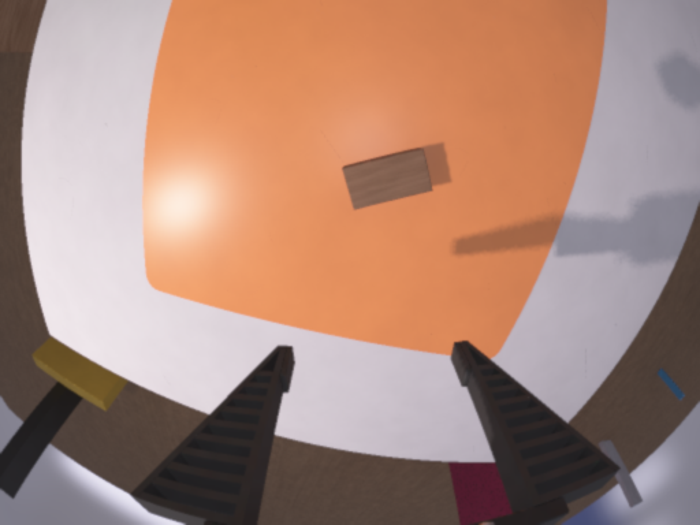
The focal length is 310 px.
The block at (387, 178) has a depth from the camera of 17.2 cm.
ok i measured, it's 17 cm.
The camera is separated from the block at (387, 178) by 17 cm.
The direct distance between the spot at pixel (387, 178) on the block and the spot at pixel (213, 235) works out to 12.8 cm.
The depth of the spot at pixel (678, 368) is 126.5 cm.
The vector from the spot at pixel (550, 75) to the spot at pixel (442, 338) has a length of 21.5 cm.
